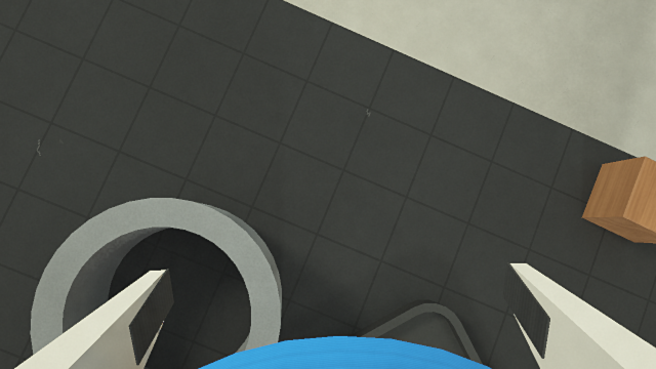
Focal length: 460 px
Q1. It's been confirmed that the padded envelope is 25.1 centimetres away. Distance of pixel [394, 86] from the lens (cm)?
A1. ~25.8 centimetres

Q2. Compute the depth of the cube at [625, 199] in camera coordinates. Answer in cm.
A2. ~23.2 centimetres

